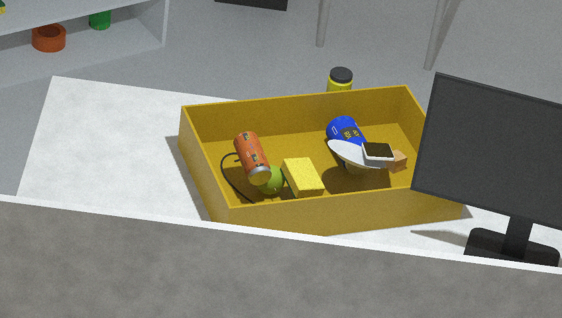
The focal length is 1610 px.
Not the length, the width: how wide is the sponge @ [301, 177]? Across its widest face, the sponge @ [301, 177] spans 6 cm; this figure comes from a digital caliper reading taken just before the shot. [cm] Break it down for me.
True size = 6.0 cm (your figure)
There's nothing to calculate: the width is 6.0 cm.
